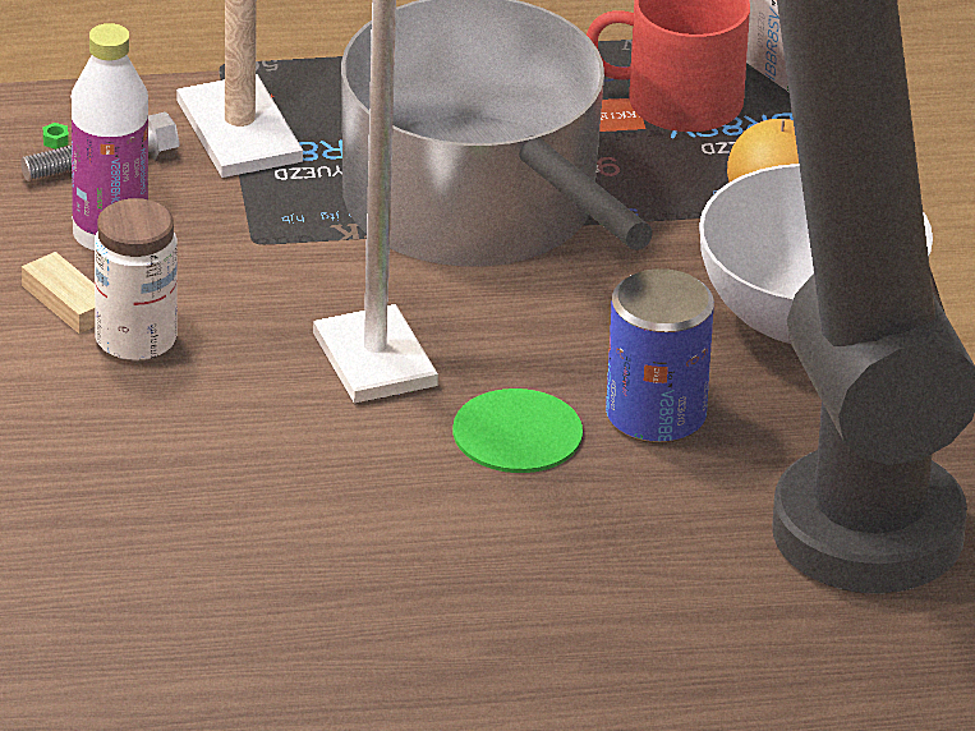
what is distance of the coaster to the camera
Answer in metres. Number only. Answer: 4.62
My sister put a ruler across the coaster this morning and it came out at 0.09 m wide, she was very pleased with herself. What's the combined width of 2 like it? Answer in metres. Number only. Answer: 0.18
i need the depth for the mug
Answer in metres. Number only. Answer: 4.69
